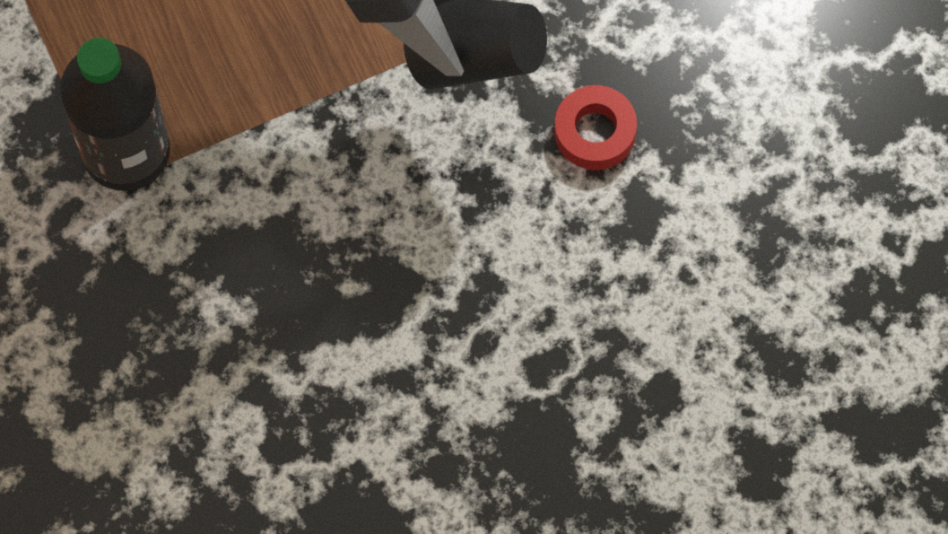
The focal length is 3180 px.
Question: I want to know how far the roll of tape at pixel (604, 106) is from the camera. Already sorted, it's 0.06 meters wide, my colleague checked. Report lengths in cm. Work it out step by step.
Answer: True span = 6.0 cm, as given
Edges: (555, 127), (636, 127)
Span in the image = 636 − 555 = 81 px
Depth = focal length × true span ÷ span in the image = 3180 × 6.0 ÷ 81 = 235.6 cm
